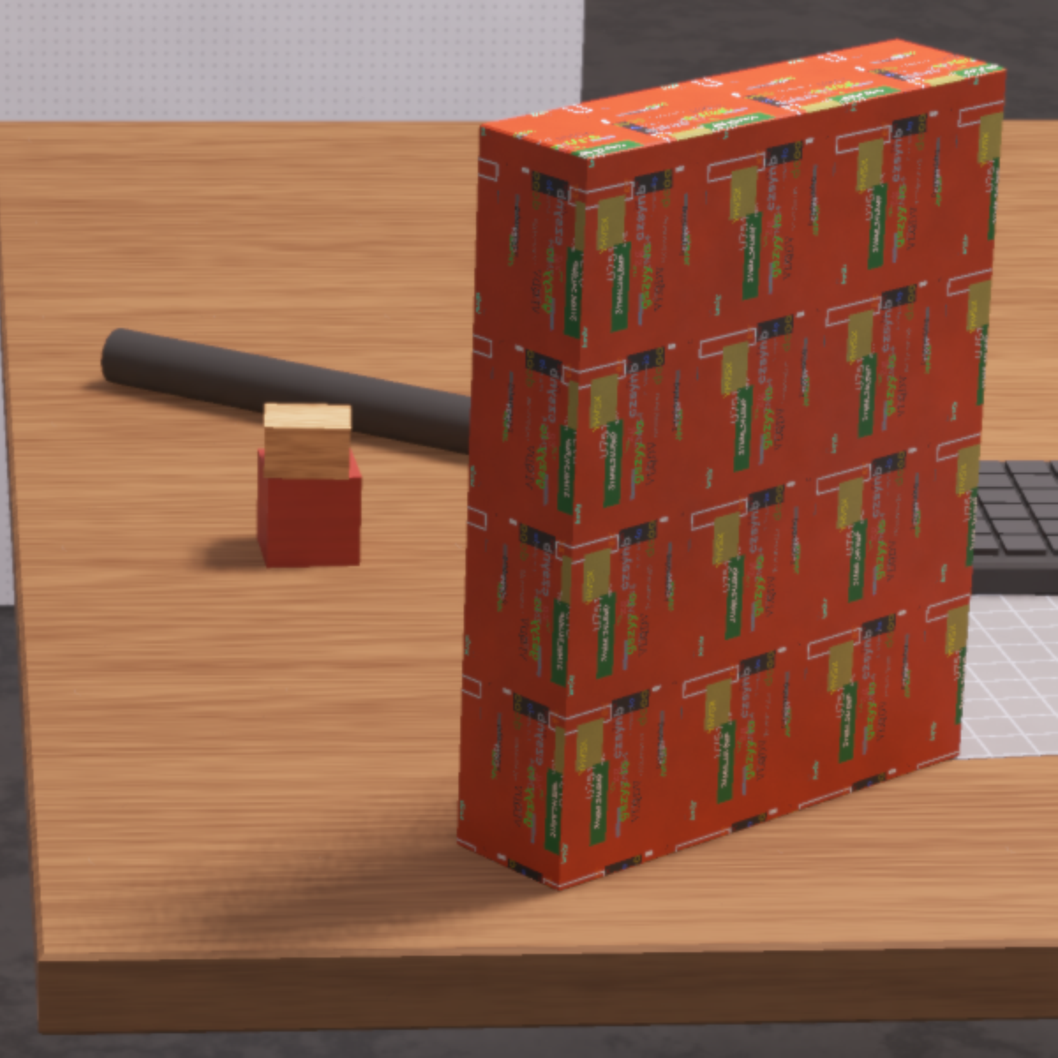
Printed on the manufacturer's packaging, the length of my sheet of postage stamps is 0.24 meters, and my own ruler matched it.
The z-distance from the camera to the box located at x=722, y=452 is 1.66 meters.
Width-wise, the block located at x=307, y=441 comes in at 0.03 meters.
